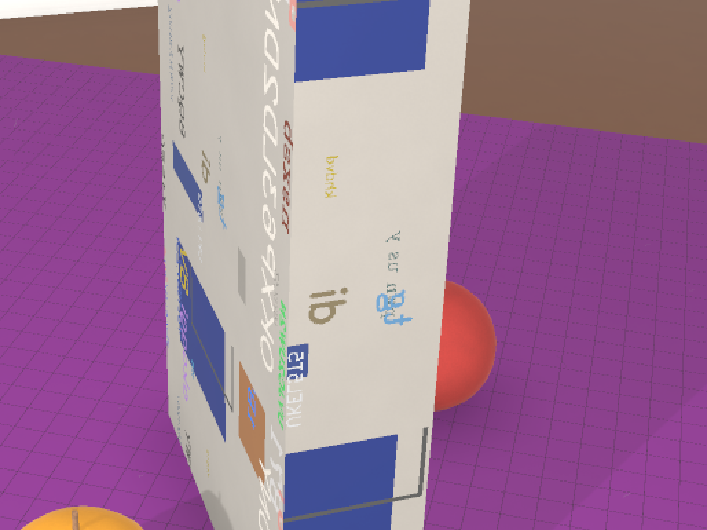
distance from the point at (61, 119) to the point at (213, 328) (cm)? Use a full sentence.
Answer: A straight line from the point at (61, 119) to the point at (213, 328) would be 48.4 cm long.
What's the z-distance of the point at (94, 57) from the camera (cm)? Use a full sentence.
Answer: The point at (94, 57) sits 317.4 cm from the camera.
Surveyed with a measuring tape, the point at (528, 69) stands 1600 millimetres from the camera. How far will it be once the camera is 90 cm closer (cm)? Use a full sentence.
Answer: Going by the figure you gave, it's 70 cm.
